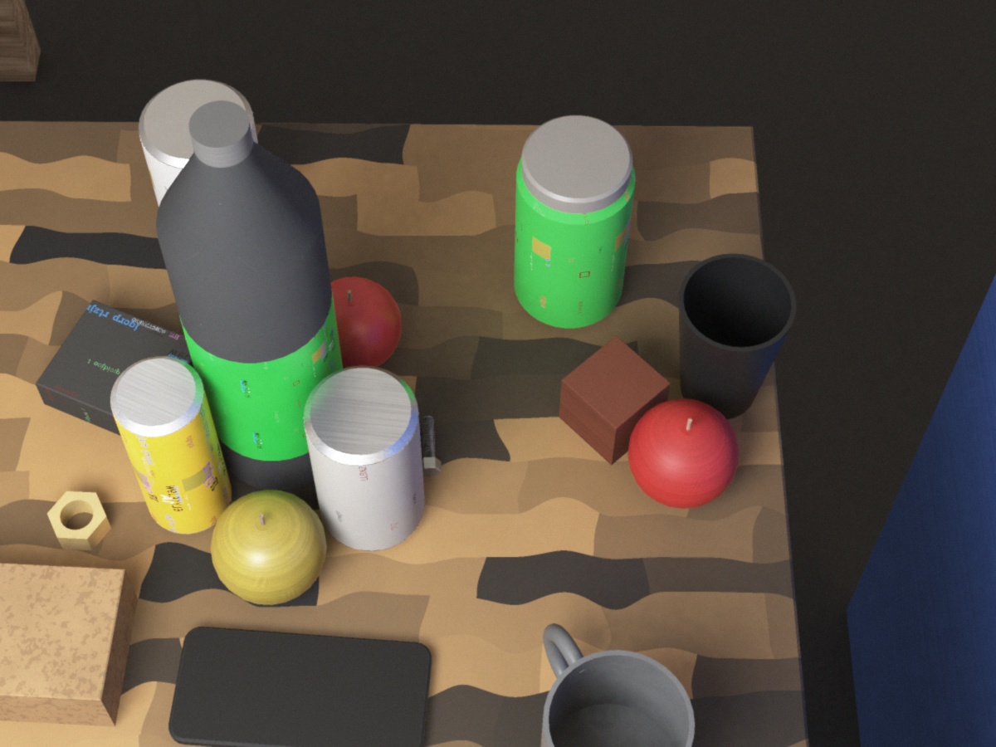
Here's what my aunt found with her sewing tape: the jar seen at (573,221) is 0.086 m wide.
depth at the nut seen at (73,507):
1.304 m.
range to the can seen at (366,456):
1.175 m.
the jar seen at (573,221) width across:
0.086 m.
